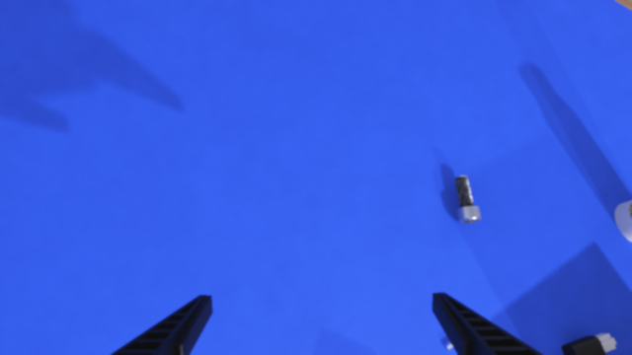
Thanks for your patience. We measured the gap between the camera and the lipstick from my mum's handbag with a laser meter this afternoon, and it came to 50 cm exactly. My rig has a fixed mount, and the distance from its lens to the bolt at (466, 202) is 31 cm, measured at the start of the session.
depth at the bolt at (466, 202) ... 31 cm
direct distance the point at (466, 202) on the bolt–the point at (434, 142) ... 7 cm
